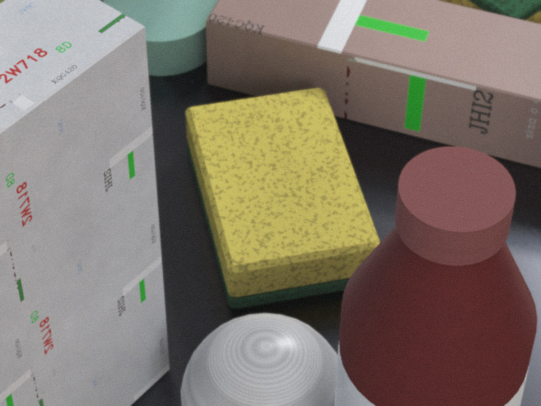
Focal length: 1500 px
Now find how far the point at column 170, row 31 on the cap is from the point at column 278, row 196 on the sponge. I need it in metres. 0.11 m
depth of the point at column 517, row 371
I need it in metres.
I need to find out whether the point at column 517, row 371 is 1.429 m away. 0.412 m
